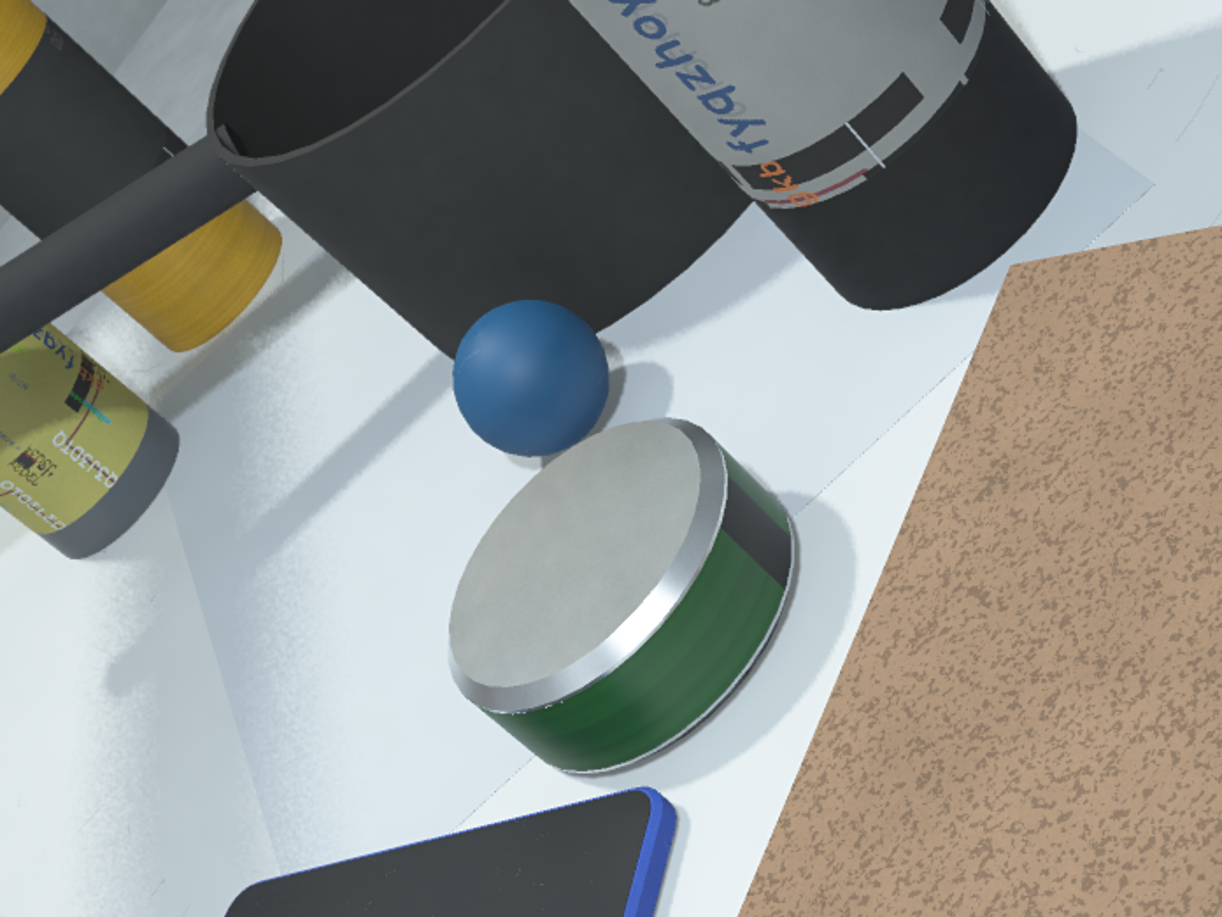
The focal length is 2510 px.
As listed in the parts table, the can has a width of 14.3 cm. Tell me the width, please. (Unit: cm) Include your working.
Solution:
Real size ~ 14.3 cm (from the question)
No estimate is needed, so the answer is 14.3 cm.
